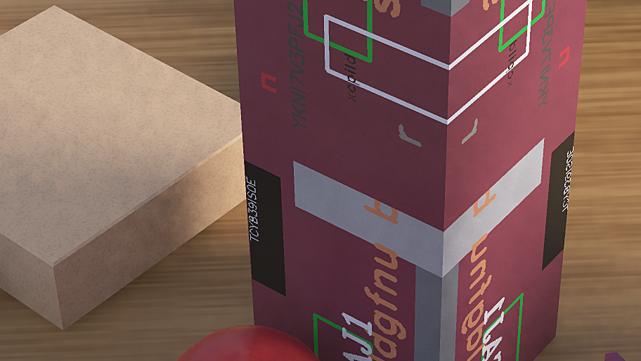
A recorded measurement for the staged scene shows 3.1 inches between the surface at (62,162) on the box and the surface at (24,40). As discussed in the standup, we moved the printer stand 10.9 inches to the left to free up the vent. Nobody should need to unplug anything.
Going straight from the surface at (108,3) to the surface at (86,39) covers 3.1 inches.
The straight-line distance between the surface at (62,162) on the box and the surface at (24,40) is 3.1 inches.
